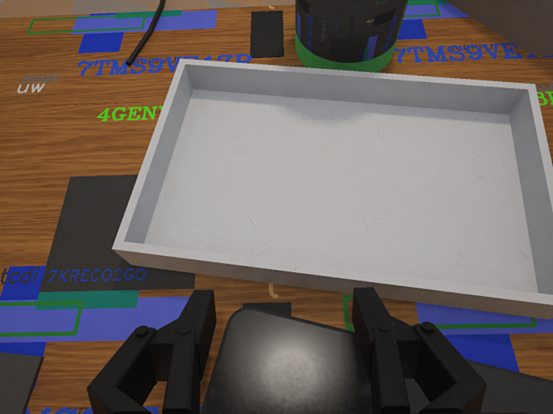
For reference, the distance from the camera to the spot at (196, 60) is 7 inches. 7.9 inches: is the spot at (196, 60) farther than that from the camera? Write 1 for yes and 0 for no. 0
